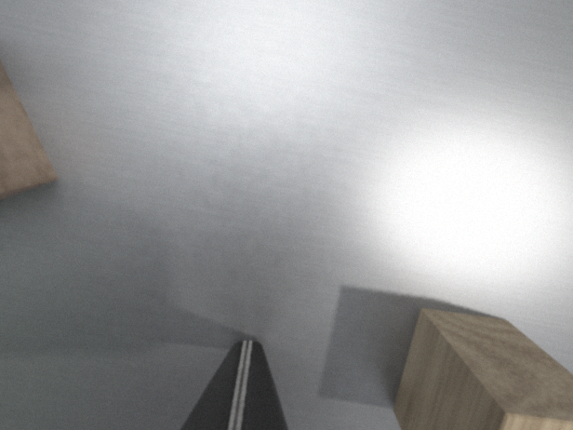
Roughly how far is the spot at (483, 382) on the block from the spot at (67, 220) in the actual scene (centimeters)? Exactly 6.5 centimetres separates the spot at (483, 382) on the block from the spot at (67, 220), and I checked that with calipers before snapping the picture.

6.5 centimeters

